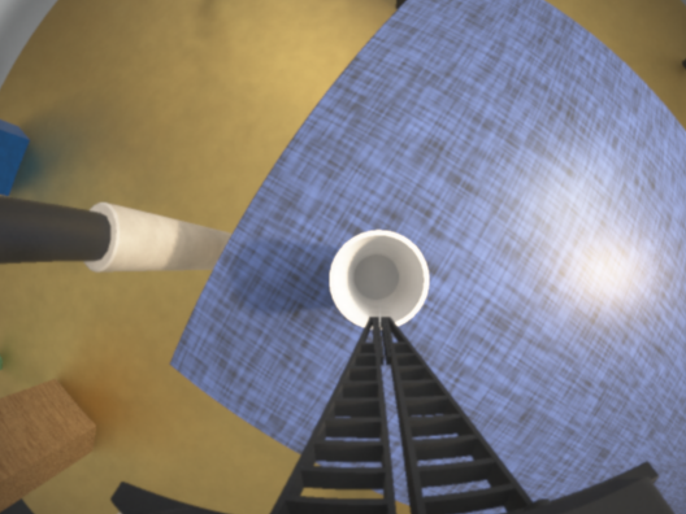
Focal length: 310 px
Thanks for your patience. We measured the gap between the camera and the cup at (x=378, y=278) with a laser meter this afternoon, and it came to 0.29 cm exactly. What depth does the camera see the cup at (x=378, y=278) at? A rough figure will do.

It looks closer to 0.29 meters, so I'd double-check that 0.29 cm.

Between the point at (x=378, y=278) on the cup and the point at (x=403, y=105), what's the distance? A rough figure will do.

Approx. 0.19 meters

